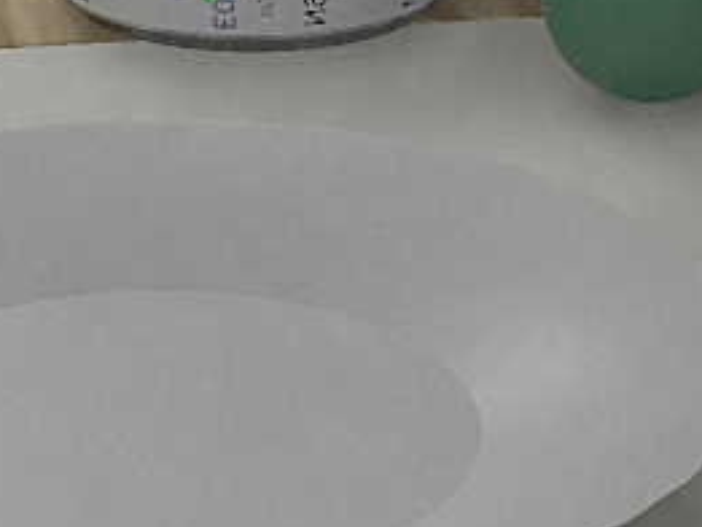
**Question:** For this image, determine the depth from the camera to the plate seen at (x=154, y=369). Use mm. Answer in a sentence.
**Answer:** In camera coordinates, the plate seen at (x=154, y=369) has a depth of 377 mm.

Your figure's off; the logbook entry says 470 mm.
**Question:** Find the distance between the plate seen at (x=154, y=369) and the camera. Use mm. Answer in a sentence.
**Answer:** The depth of the plate seen at (x=154, y=369) is 470 mm.

